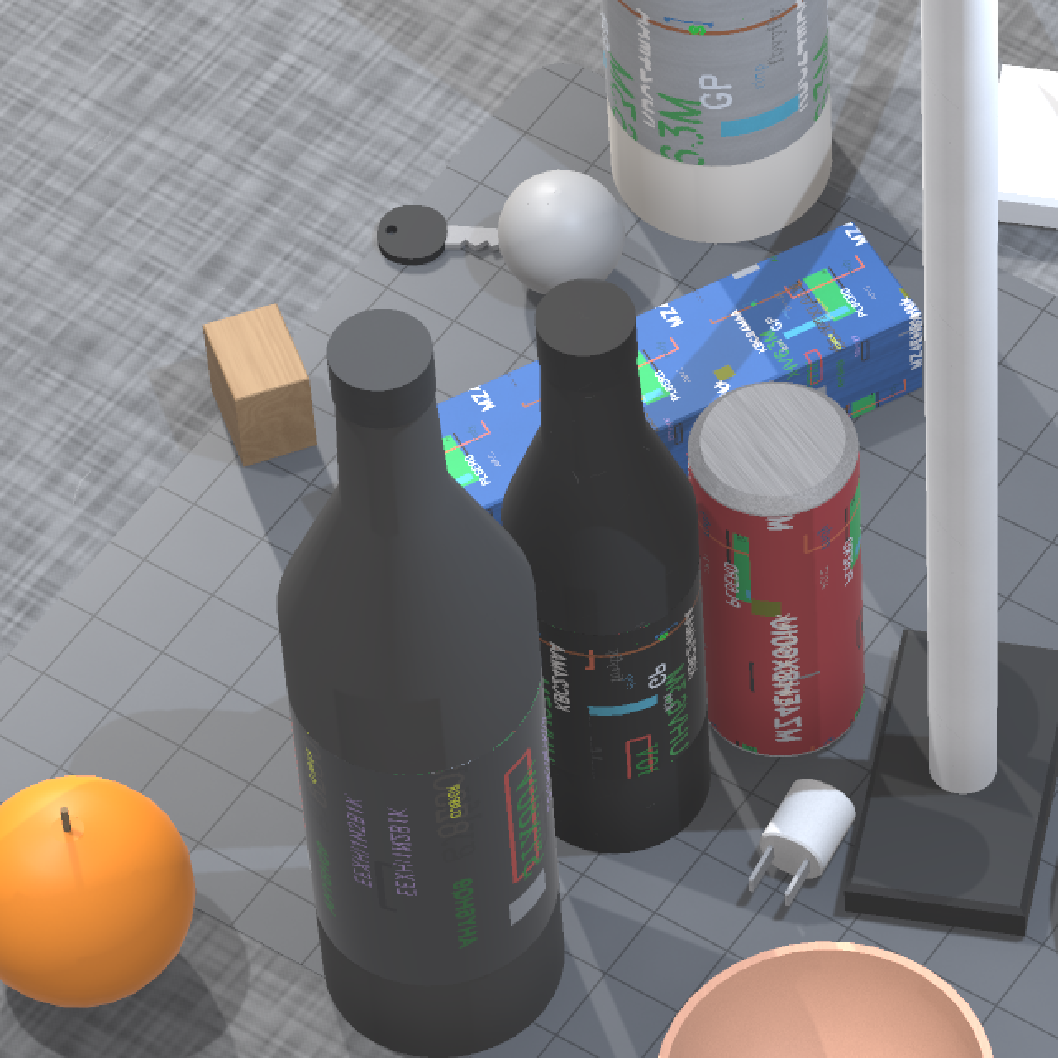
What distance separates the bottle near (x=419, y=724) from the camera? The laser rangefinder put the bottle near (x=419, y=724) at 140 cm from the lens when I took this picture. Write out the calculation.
Distance from the camera = 140.0 cm (as stated)
No estimate is needed, so the answer is 140.0 cm.
